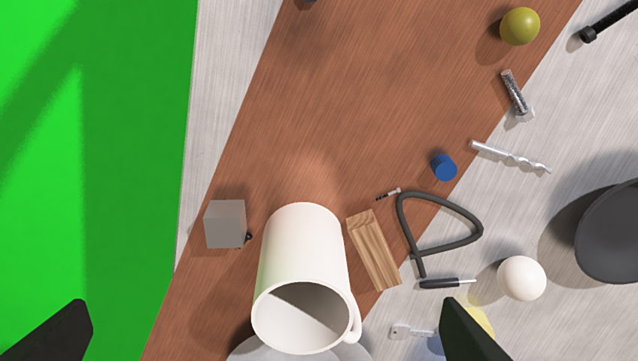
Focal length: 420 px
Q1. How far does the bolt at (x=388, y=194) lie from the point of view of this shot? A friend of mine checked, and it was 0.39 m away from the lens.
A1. The depth is 0.39 m.

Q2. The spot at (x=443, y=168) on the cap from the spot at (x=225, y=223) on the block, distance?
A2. I get 0.194 m.

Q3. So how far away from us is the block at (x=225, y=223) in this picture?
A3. The depth is 0.366 m.

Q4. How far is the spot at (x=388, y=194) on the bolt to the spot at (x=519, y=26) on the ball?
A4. I get 0.17 m.

